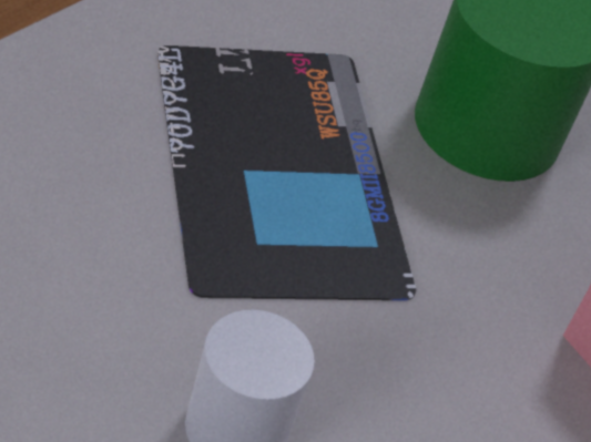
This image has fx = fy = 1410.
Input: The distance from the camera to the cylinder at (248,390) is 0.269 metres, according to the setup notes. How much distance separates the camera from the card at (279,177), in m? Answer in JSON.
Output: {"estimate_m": 0.346}
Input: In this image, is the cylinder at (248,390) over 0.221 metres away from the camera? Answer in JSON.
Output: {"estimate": true}
